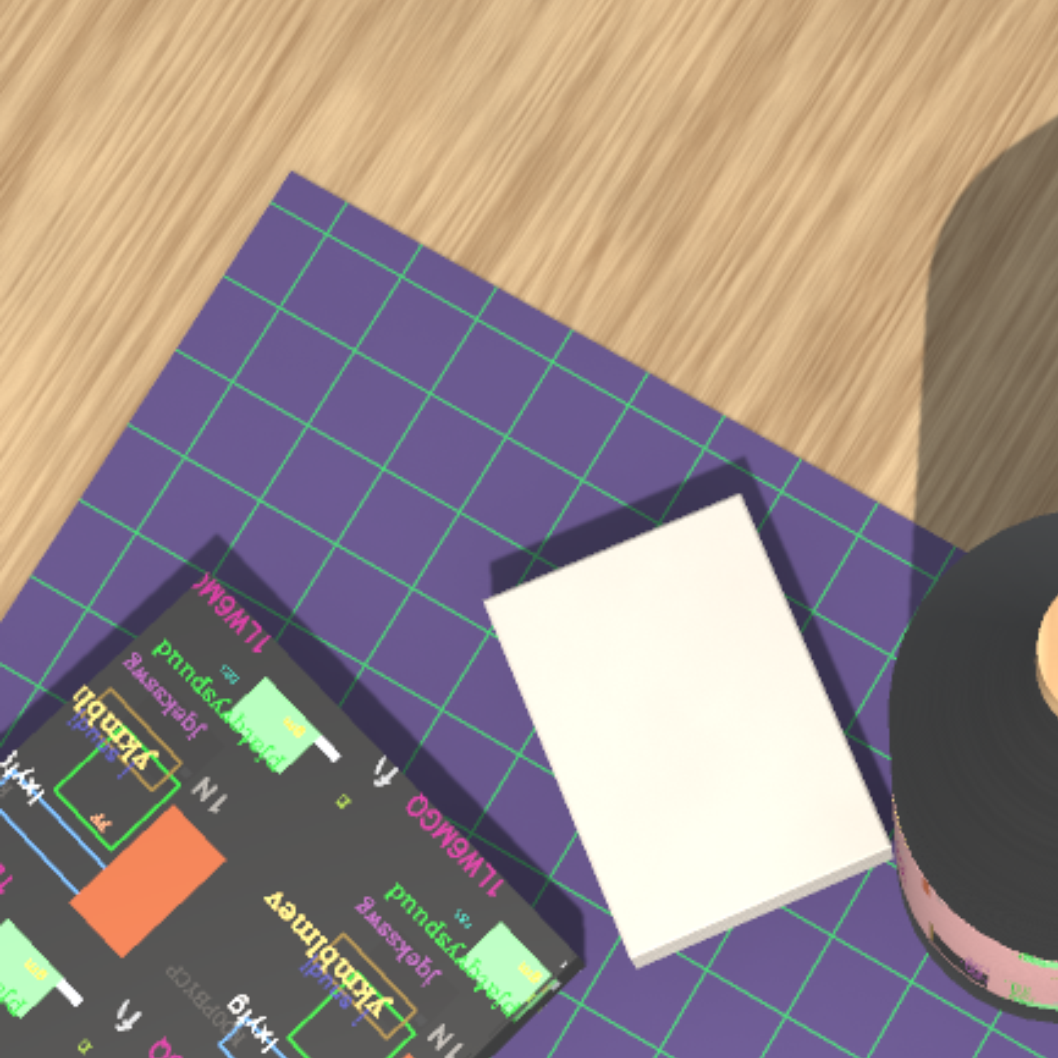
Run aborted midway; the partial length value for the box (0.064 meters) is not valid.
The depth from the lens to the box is 1.046 meters.
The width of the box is 0.072 meters.
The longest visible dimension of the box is 0.103 meters.
